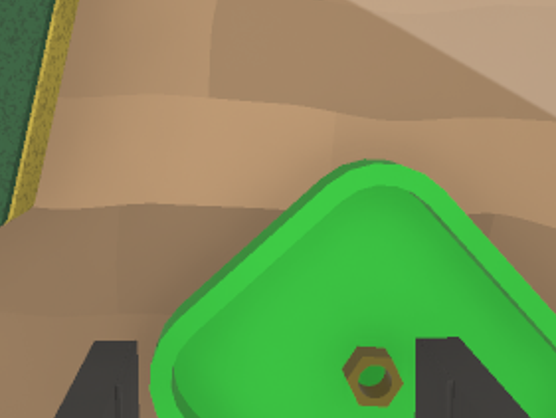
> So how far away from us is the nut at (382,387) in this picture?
Approximately 173 mm
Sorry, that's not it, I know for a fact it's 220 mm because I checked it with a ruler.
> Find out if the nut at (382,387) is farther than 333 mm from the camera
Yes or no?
No
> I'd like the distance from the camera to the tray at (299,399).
Approximately 223 mm
